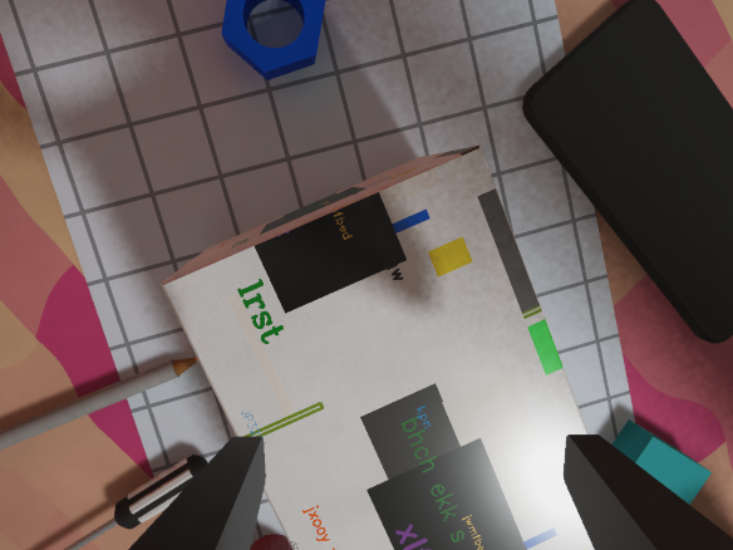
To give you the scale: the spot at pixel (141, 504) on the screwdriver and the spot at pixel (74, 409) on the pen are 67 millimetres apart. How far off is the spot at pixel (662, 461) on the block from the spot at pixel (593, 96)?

228 millimetres

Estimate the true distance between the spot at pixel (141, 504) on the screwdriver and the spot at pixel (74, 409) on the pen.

67 millimetres

